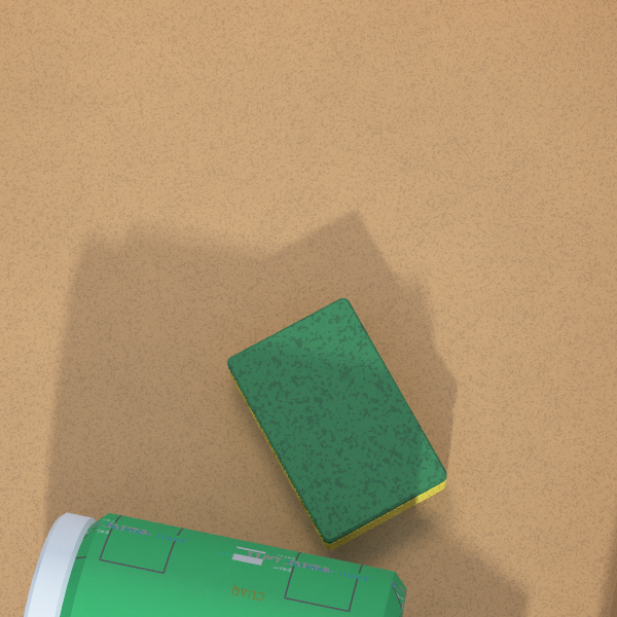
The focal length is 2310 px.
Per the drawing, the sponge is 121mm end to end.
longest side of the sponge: 121mm
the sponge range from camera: 1280mm
